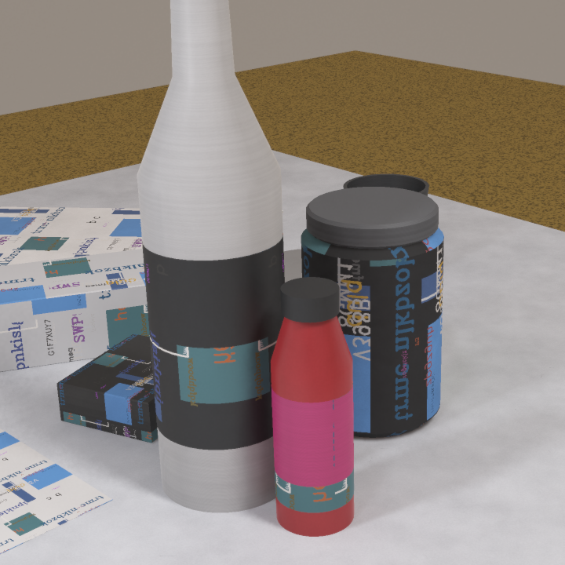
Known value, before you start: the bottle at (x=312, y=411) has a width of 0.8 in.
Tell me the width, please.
0.8 in
